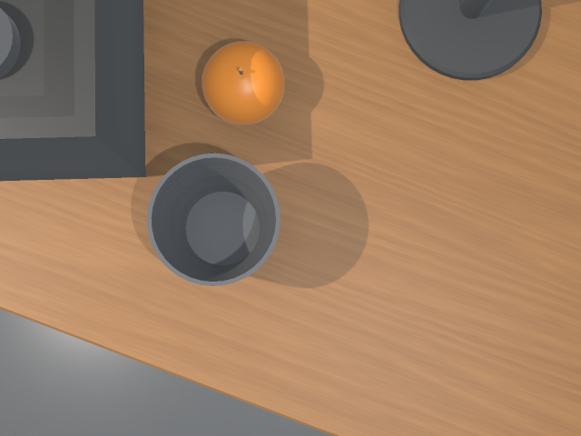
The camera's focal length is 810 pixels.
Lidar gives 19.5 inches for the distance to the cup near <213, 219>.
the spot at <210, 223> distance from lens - 19.5 inches
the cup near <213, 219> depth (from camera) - 19.5 inches
